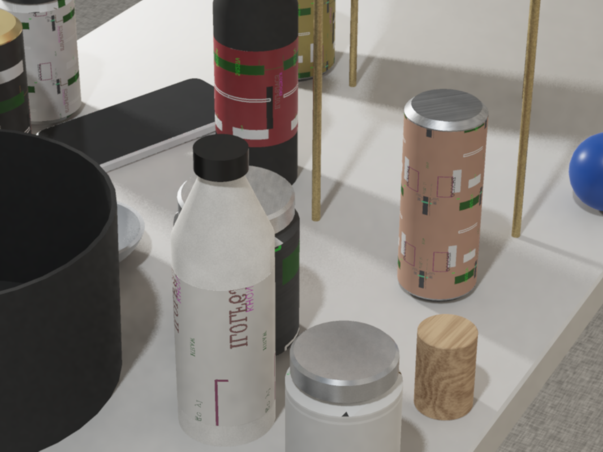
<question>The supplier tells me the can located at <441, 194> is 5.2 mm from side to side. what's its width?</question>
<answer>I think there's been a mix-up: it looks like 5.2cm, not 5.2 mm.</answer>
